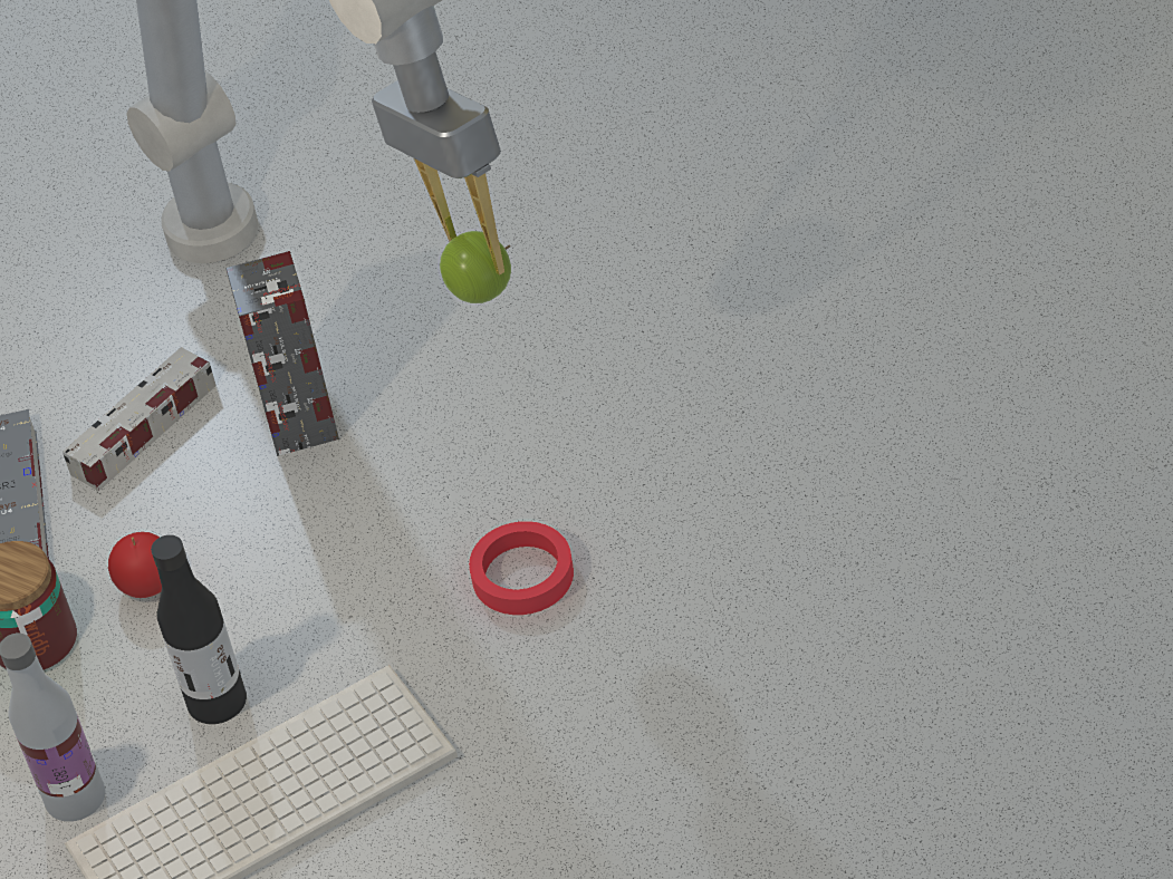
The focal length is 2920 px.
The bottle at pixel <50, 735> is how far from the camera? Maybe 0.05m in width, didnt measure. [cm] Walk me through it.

True size ~ 5.8 cm
Opposite edges: (16, 738), (76, 715)
Apparent size = sqrt((76 - 16)**2 + (738 - 715)**2) = 64 px
Depth = focal length * true size / apparent size = 2920 * 5.8 / 64 = 264.6 cm
